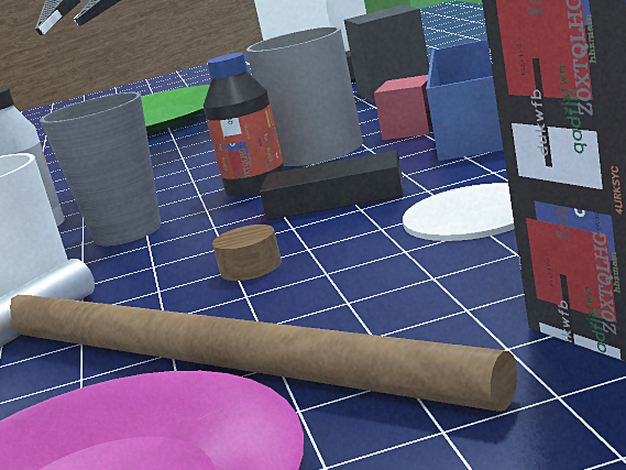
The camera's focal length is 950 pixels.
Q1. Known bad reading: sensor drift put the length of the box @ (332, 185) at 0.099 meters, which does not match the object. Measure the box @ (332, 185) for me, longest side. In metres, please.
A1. Around 0.102 meters long.

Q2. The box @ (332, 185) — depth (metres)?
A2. 0.682 meters, roughly.

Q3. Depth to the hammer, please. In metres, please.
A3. 0.466 meters.

